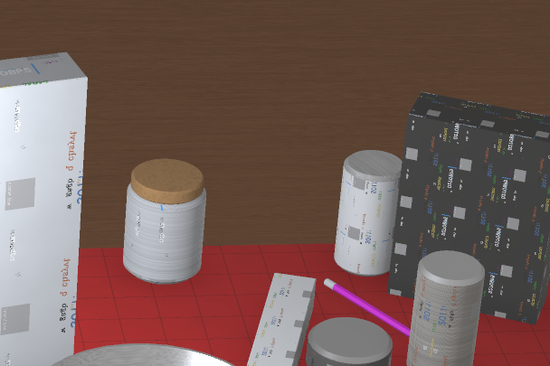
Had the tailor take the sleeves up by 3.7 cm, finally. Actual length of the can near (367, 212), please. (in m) 0.13 metres
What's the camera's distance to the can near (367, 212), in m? 2.94 metres
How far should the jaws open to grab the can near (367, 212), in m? 0.06 metres
